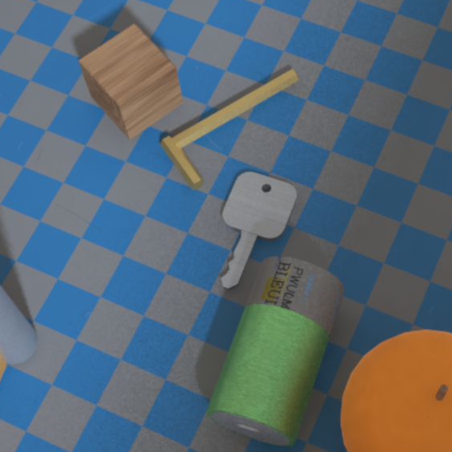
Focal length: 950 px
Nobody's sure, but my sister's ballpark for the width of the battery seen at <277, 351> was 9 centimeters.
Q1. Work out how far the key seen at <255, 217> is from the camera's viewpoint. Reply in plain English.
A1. About 38 centimeters from the camera.

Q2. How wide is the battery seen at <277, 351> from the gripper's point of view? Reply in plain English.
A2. I'd say 3 centimeters.

